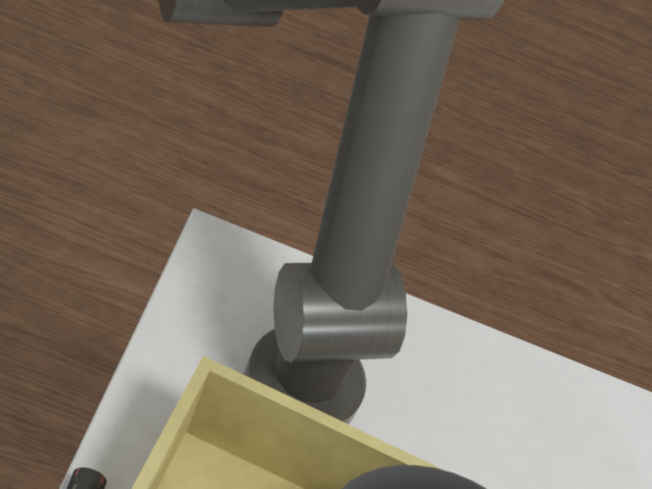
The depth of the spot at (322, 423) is 1.222 m.
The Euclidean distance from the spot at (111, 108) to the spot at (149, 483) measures 1.694 m.
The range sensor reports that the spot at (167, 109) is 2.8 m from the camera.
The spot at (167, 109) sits 2.8 m from the camera.
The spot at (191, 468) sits 1.301 m from the camera.
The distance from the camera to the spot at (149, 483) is 1.149 m.
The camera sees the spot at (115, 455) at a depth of 1.291 m.
